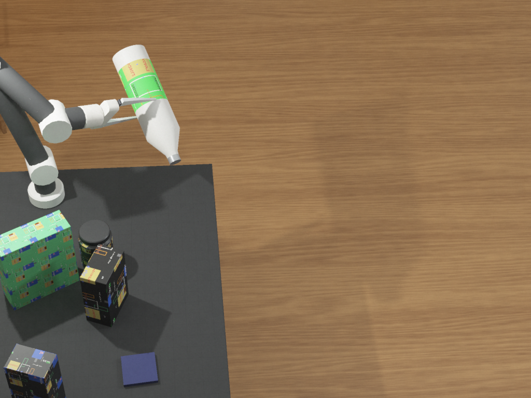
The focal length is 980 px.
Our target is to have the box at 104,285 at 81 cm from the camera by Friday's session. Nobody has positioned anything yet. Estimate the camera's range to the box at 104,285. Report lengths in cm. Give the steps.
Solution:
Physical span ≈ 19.6 cm
Edges: (99, 244), (108, 326)
Span in the image = √((108 − 99)² + (326 − 244)²) = 82 px
Distance from the camera = focal length × physical span / span in the image = 980 × 19.6 / 82 = 234.2 cm
